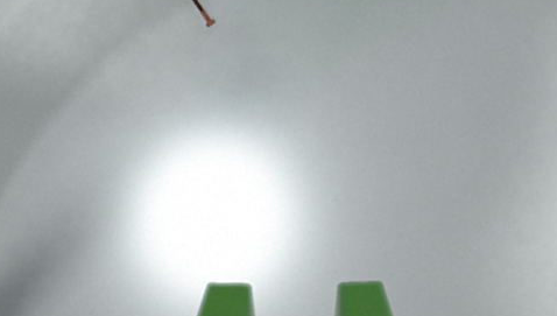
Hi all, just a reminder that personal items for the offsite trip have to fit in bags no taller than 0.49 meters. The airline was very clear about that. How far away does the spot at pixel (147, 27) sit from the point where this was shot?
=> ~0.336 meters
